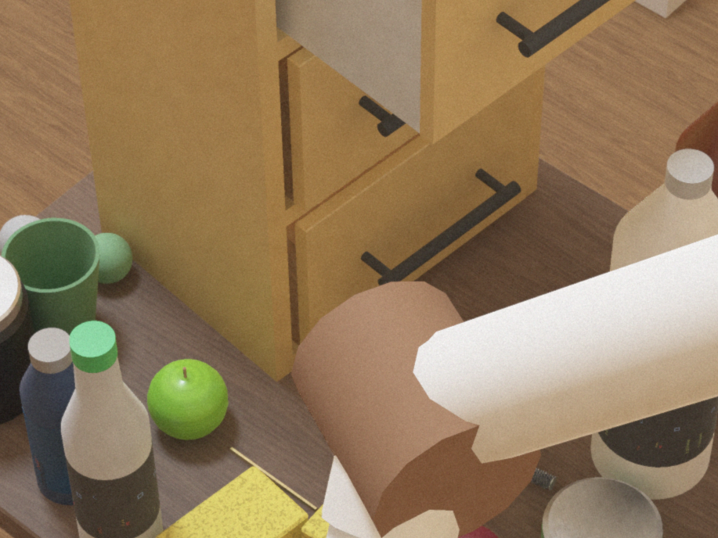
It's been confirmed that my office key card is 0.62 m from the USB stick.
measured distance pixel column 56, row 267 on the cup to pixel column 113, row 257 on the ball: 0.04 m
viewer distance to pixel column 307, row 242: 1.73 m
